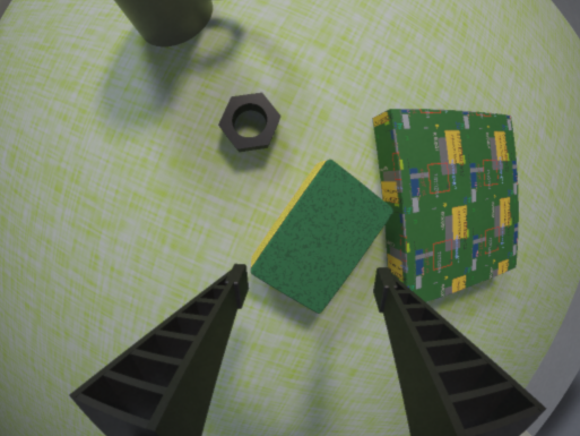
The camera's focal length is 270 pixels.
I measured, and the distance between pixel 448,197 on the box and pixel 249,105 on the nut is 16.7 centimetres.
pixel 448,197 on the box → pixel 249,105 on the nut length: 16.7 centimetres
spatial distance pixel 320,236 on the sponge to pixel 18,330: 36.7 centimetres
